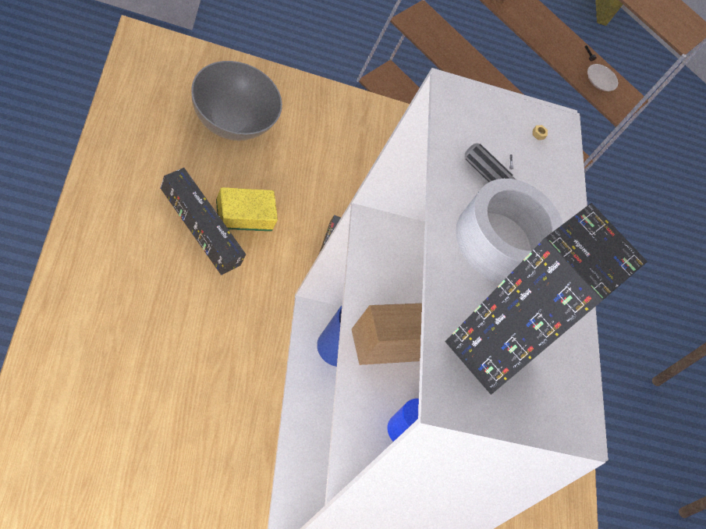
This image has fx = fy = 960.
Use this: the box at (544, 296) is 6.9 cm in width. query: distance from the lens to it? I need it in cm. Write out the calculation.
Actual span ≈ 6.9 cm (your figure)
Endpoints: (516, 266), (569, 328)
Span in the image = √((569 - 516)² + (328 - 266)²) = 82 px
Depth = focal length × actual span / span in the image = 960 × 6.9 / 82 = 80.8 cm
